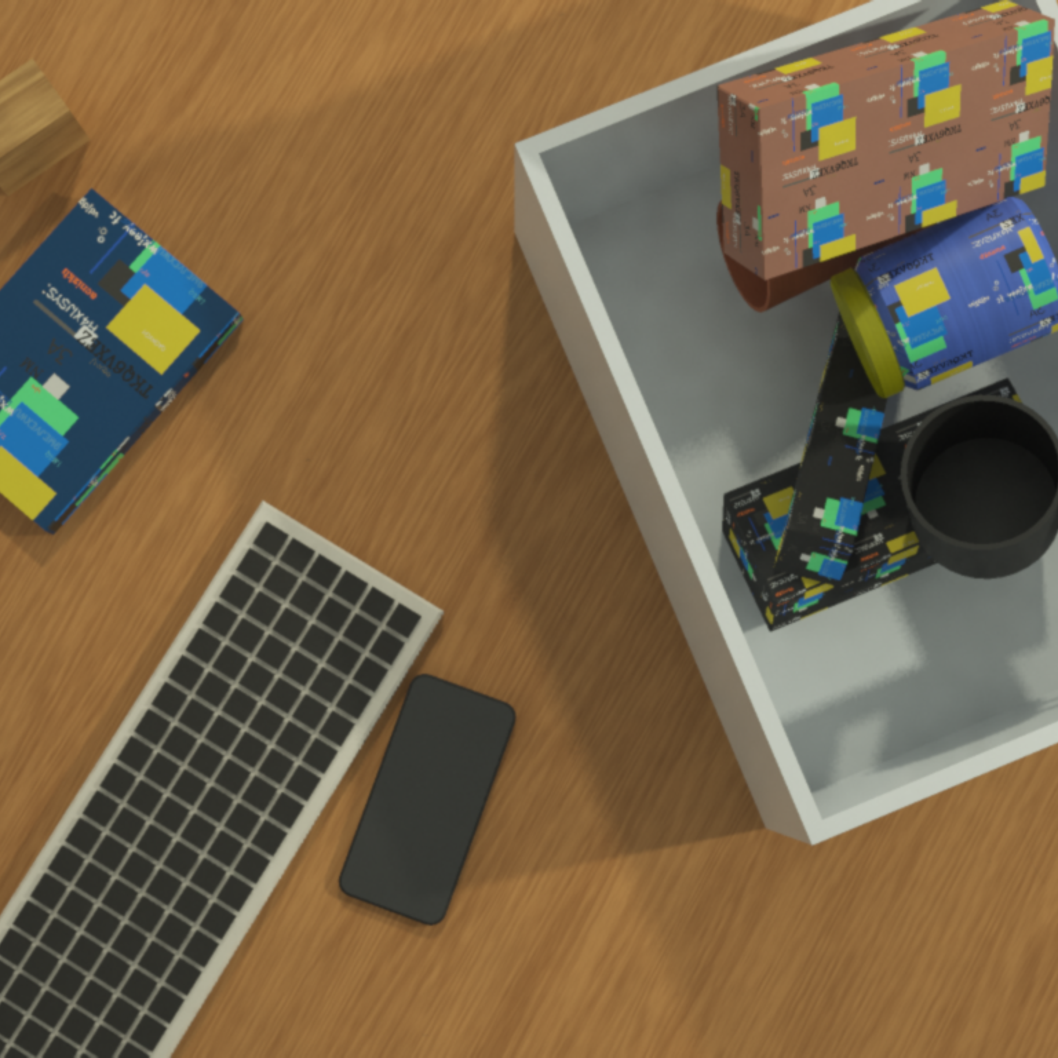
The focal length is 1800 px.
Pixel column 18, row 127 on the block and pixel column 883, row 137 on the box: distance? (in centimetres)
51.6 centimeters
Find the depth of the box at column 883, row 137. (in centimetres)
92.1 centimeters
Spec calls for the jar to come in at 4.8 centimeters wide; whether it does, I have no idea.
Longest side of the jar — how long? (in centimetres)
11.3 centimeters
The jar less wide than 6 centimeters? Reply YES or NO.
NO
